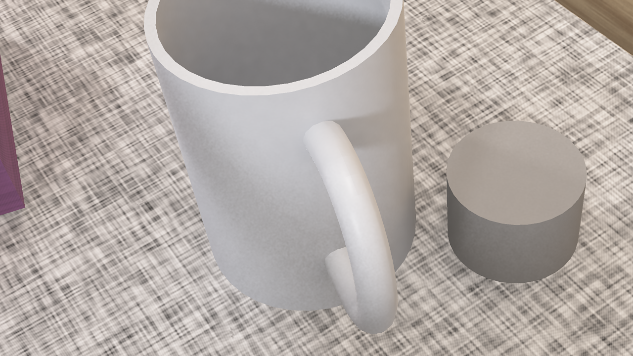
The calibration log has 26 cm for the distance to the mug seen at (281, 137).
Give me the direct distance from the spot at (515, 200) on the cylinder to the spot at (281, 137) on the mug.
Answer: 8.2 cm
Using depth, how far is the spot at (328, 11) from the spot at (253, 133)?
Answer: 6.7 cm
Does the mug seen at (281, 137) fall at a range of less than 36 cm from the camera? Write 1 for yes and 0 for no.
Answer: 1
